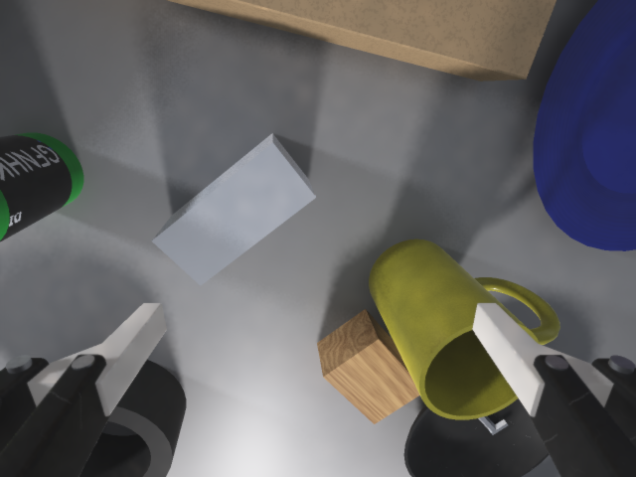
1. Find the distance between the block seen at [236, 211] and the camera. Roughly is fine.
About 20 cm.
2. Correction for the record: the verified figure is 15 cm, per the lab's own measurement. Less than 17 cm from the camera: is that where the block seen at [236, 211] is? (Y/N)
Y.
